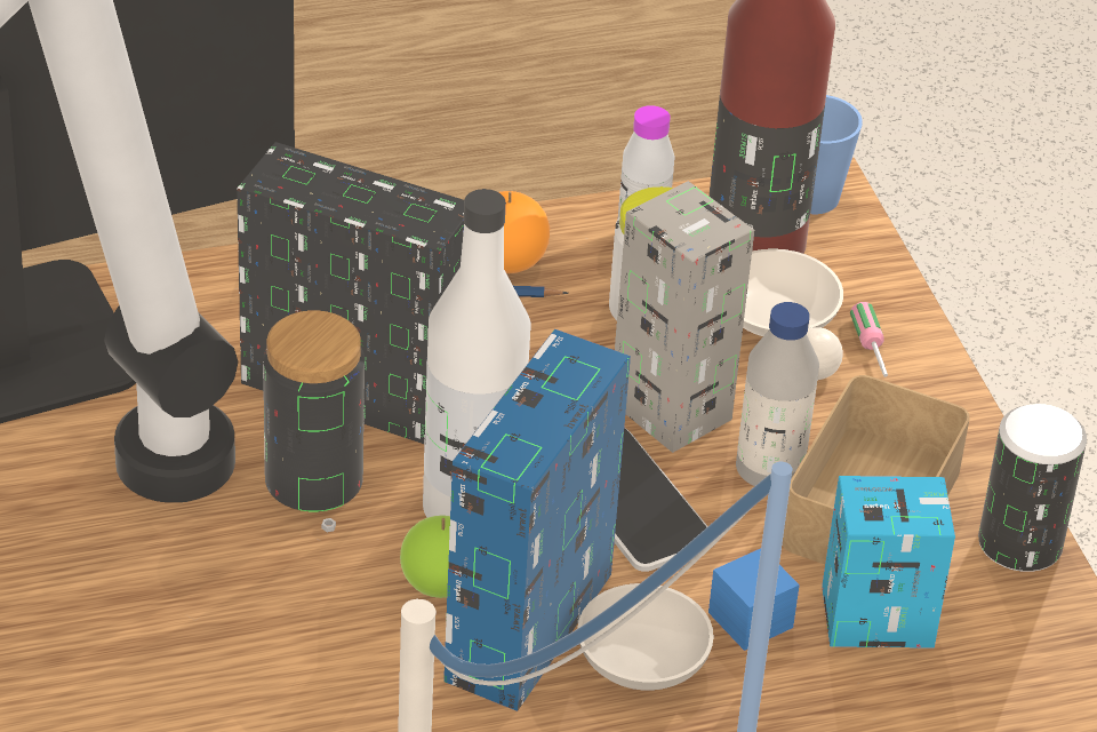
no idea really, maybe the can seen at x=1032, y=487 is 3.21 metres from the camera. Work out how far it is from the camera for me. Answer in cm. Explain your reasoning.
True size ≈ 13.3 cm
Endpoints: (1015, 570), (1048, 405)
Size in pixels = √((1048 − 1015)² + (570 − 405)²) = 168 px
Focal length ≈ 3120 px
Depth = focal length × true size / size in pixels = 3120 × 13.3 / 168 = 247.0 cm
